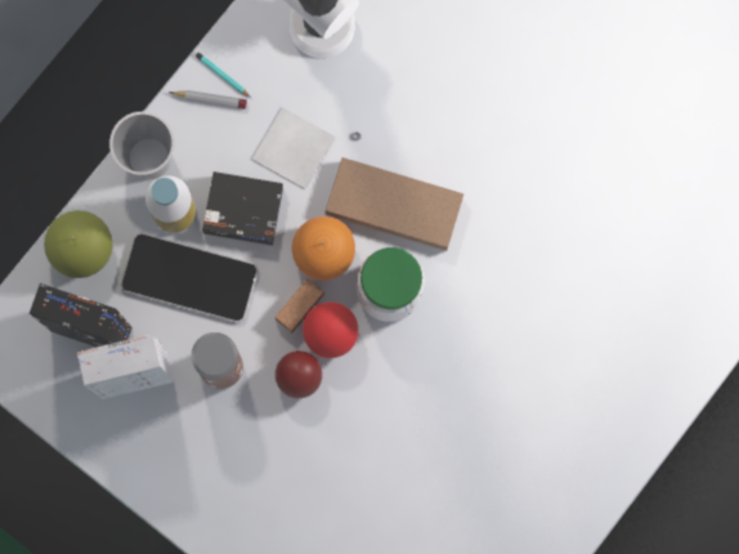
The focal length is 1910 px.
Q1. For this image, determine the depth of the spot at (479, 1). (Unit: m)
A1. Somewhere near 2.35 m.

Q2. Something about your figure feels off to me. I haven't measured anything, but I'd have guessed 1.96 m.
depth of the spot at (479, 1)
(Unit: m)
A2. Estimated at 2.35 m.

